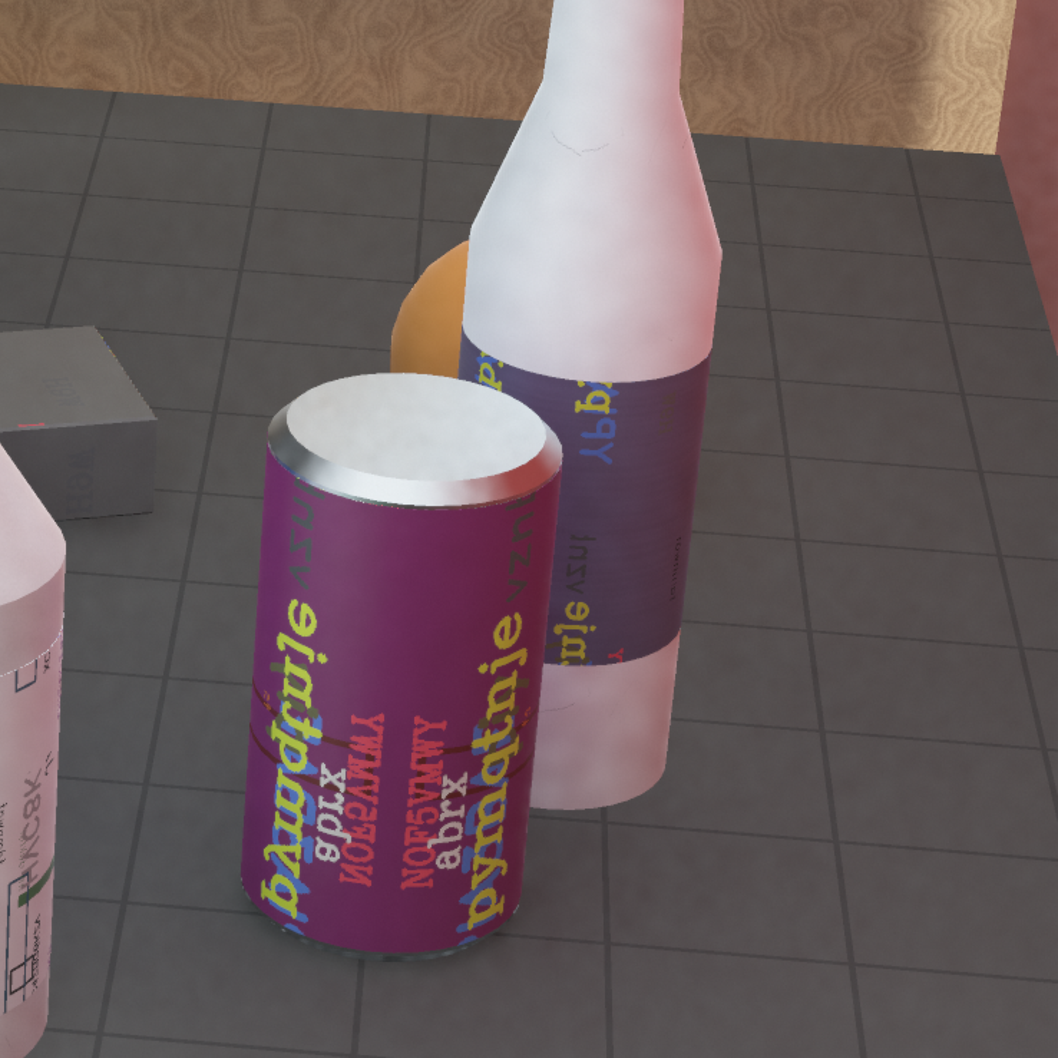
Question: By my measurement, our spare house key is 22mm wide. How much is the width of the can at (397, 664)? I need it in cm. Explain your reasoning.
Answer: Depth ≈ 91.3 cm
Opposite edges: (255, 658), (541, 676)
Size in the image = √((541 − 255)² + (676 − 658)²) = 287 px
Focal length ≈ 4050 px
Physical size = depth × size in the image / focal length = 91.3 × 287 / 4050 = 6.5 cm
